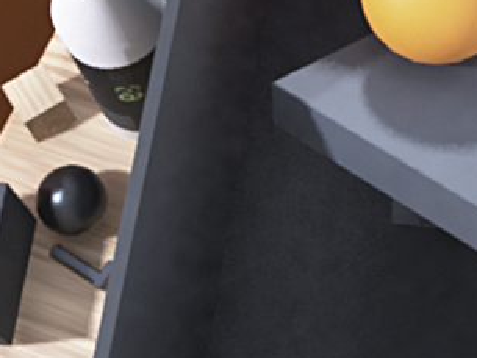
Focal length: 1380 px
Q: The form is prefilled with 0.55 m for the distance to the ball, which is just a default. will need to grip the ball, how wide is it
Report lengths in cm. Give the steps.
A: Distance: about 75.4 cm
Endpoints: (35, 200), (107, 200)
Apparent size = 107 - 35 = 72 px
True size = distance * apparent size / focal length = 75.4 * 72 / 1380 = 3.9 cm
